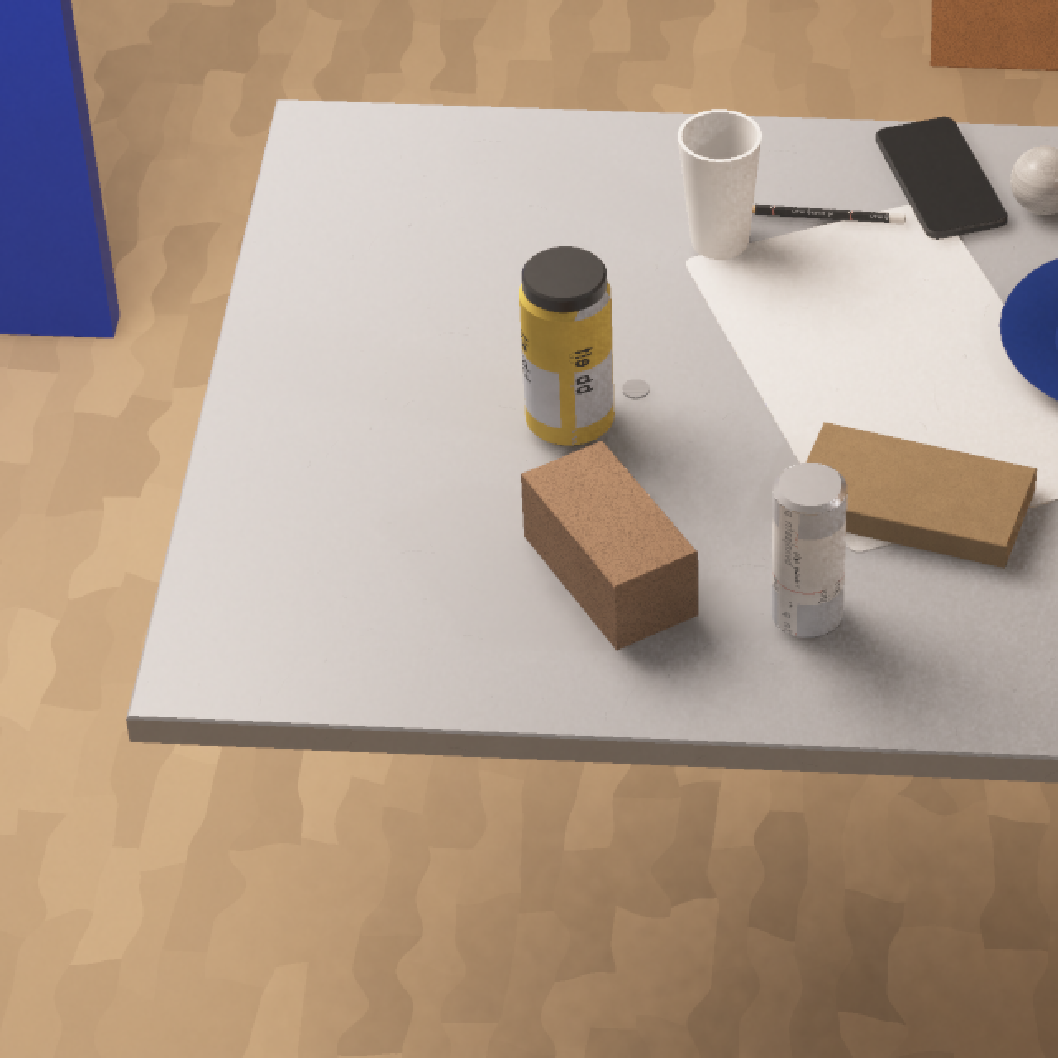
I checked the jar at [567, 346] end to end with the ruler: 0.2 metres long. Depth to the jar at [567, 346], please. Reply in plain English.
Depth: 3.35 metres.
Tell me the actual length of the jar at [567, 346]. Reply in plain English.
You said it's 0.2 metres.
